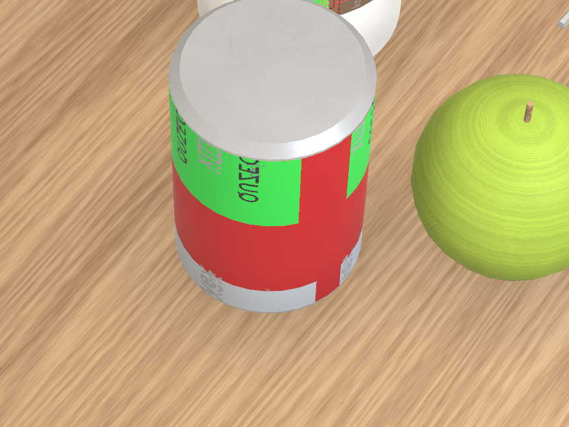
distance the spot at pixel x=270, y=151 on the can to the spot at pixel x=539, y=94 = 120 millimetres
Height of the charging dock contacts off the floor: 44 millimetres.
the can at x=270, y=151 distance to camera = 695 millimetres
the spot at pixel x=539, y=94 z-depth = 757 millimetres
